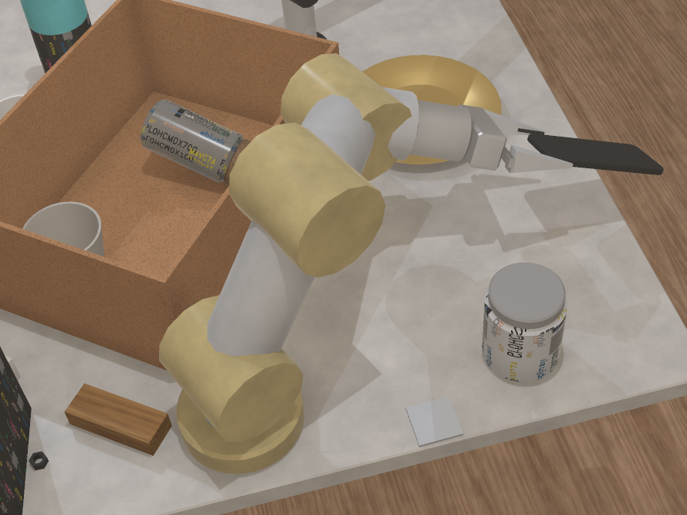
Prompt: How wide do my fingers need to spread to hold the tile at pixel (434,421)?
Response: approximately 5 centimetres

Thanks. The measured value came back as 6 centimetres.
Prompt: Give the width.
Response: 6 centimetres

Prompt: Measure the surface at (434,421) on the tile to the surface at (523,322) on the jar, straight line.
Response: approximately 19 centimetres

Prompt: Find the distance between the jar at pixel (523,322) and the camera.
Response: approximately 137 centimetres

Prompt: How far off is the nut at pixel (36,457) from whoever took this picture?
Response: approximately 141 centimetres

